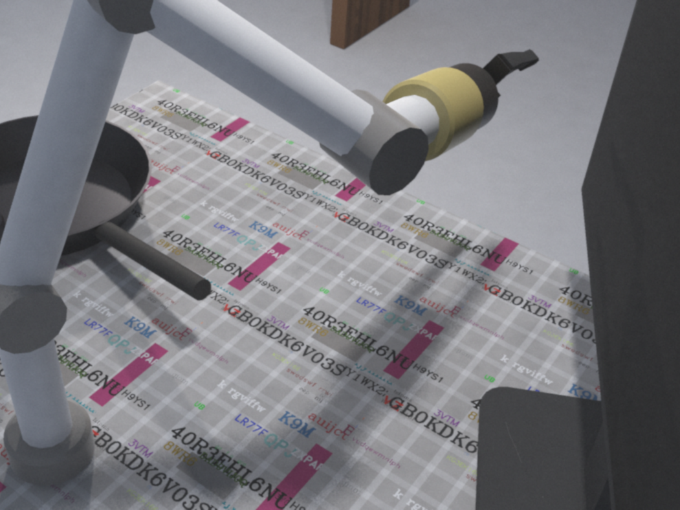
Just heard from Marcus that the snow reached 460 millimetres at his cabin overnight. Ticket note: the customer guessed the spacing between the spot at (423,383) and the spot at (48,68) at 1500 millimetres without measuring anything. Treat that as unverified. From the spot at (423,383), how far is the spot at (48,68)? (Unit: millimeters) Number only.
1994
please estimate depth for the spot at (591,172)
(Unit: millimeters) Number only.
885
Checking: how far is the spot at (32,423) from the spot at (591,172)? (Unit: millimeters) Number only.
563
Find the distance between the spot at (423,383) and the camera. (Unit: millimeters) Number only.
860
